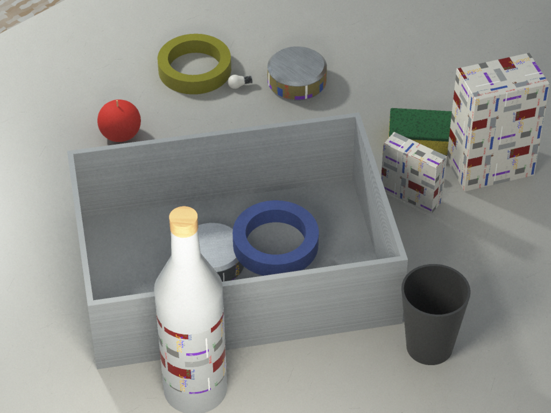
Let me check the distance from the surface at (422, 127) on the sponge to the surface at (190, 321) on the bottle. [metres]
The 3D distance between the surface at (422, 127) on the sponge and the surface at (190, 321) on the bottle comes to 0.56 meters.
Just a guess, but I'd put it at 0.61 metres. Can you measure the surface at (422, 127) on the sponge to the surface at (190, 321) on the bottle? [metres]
Taking depth into account, the surface at (422, 127) on the sponge and the surface at (190, 321) on the bottle are 0.56 meters apart.
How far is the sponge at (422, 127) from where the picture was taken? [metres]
Seen from the camera, the sponge at (422, 127) lies at a depth of 2.09 meters.
